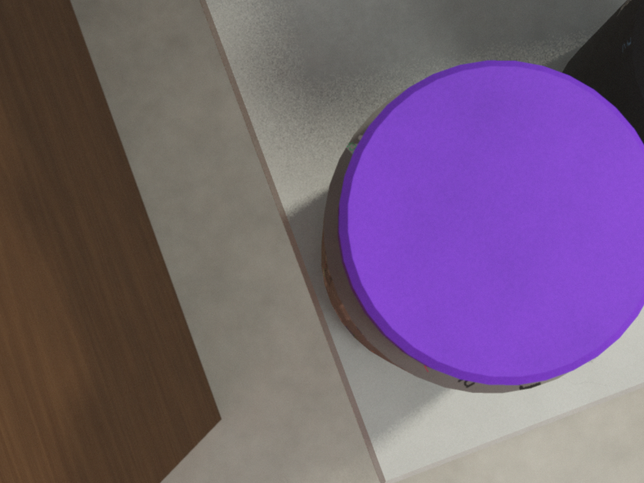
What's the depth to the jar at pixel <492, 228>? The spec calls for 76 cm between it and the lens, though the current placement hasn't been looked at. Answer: 20.1 cm
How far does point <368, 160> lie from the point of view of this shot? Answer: 20.2 cm
